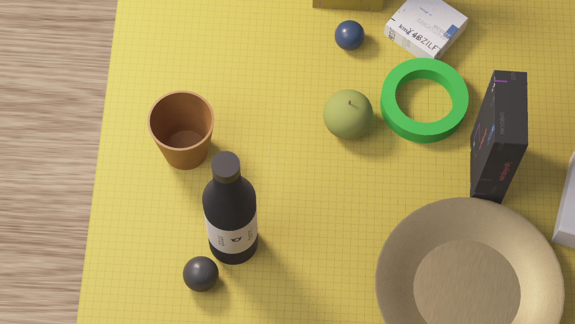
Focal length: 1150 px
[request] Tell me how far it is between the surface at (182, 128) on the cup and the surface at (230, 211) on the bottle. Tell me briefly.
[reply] That's roughly 24 centimetres.
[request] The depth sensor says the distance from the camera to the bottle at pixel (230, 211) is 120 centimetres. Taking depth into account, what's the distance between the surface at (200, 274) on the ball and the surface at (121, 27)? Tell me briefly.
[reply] 36 centimetres
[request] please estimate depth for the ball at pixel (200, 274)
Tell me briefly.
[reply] 129 centimetres from the camera.
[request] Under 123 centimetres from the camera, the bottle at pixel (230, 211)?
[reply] yes
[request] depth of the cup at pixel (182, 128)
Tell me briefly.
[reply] The depth is 140 centimetres.
